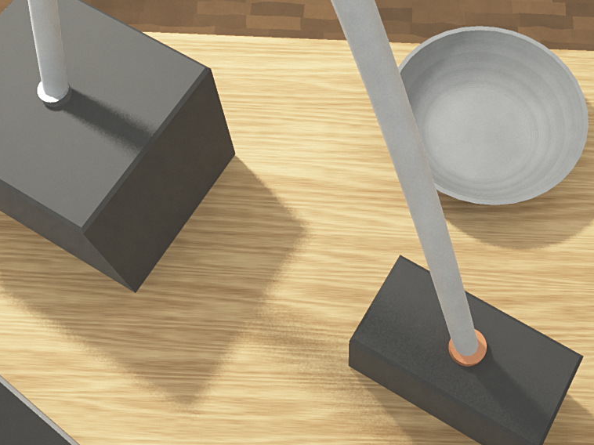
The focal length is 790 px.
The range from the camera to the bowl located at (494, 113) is 51.3 centimeters.
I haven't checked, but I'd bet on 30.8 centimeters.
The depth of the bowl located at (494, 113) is 51.3 centimeters.
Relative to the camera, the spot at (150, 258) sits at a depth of 47.7 centimeters.
